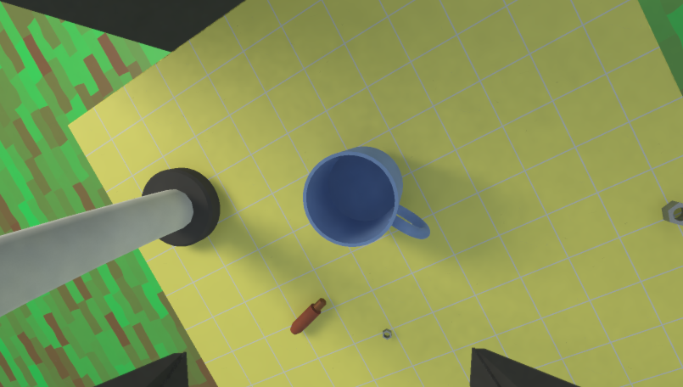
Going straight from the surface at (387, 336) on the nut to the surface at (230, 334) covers 193 millimeters.
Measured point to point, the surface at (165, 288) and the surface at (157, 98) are 229 millimeters apart.
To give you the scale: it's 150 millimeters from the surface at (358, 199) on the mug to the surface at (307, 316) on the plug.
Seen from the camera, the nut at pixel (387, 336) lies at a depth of 444 millimeters.
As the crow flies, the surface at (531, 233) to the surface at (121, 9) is 684 millimeters.
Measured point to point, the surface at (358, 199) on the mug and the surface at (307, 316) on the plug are 150 millimeters apart.
